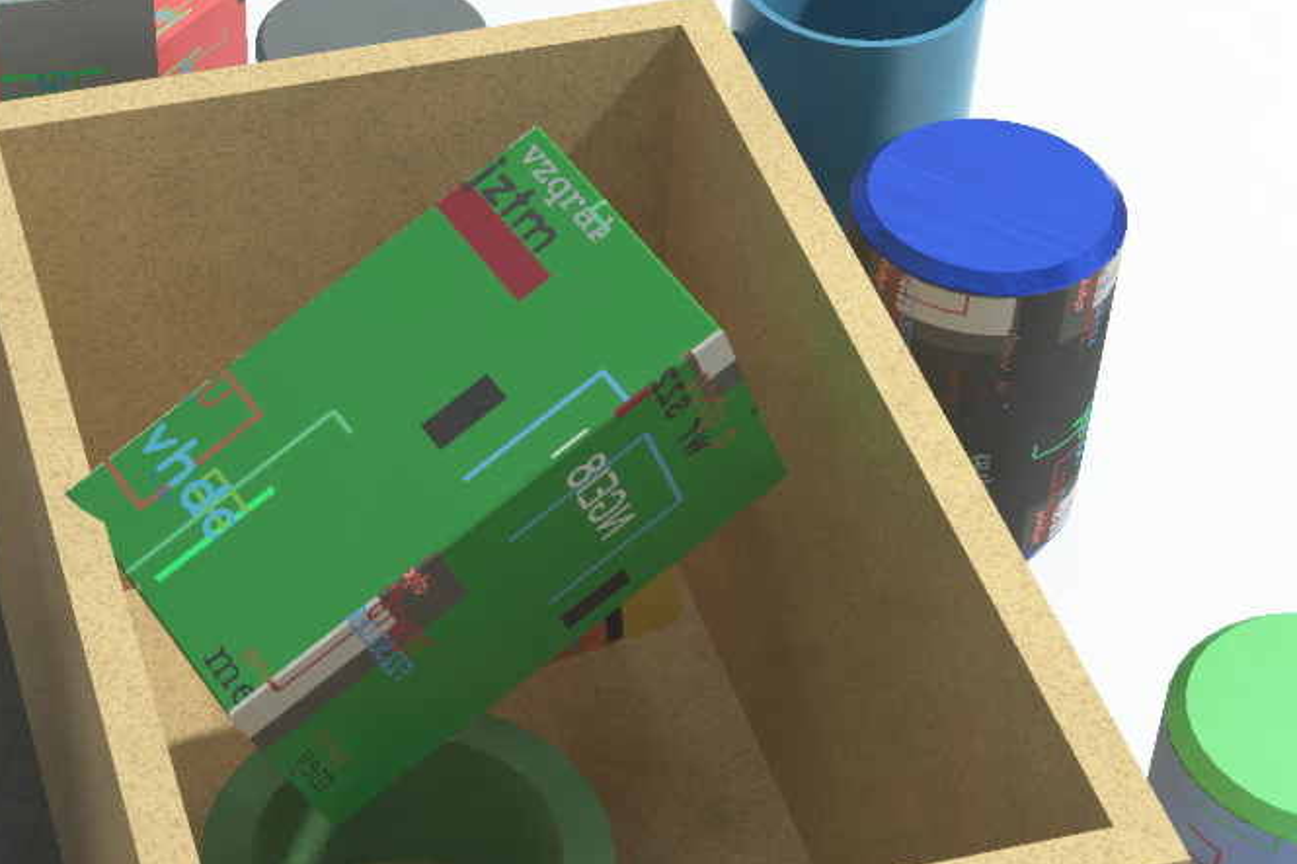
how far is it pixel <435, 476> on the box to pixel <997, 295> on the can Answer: Around 234 mm.
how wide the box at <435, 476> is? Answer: Around 131 mm.
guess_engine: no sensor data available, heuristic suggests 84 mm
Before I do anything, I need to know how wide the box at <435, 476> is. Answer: Around 131 mm.
